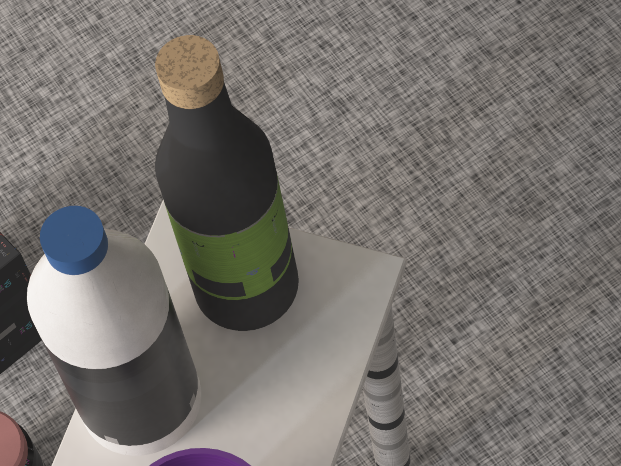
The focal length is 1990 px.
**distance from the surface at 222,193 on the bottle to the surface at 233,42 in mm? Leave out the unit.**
587

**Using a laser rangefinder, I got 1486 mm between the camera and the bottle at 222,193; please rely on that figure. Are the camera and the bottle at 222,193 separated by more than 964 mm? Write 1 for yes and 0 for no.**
1

